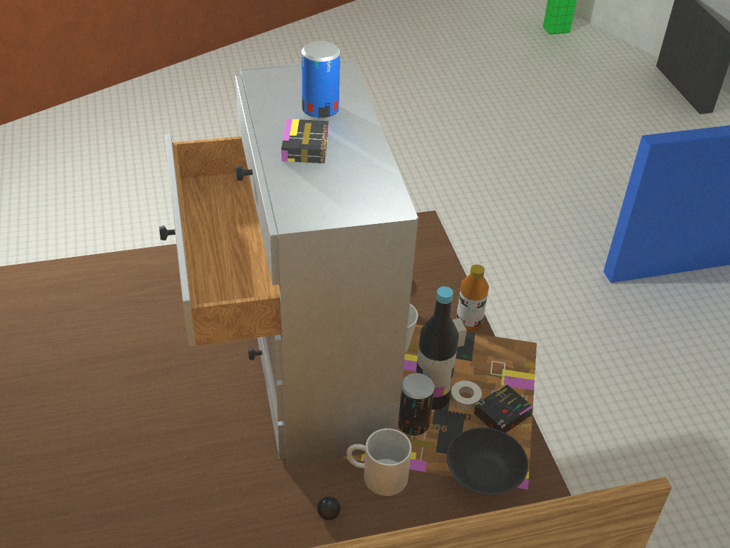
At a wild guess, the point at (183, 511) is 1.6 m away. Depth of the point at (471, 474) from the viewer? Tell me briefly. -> 1.82 m, roughly.
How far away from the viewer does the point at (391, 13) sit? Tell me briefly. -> I'd say 4.53 m.
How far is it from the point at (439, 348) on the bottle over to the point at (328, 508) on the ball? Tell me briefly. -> Straight line: 0.37 m.
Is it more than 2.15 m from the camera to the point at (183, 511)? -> no
